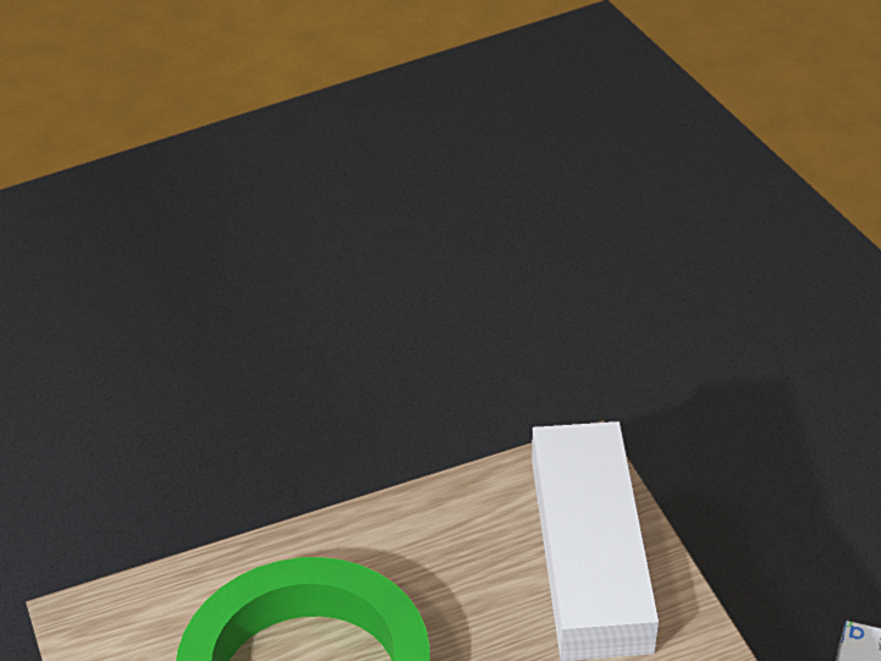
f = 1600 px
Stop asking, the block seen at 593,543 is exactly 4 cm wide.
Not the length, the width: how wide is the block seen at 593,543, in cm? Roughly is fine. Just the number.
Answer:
4
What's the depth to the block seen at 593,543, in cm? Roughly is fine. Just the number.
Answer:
66
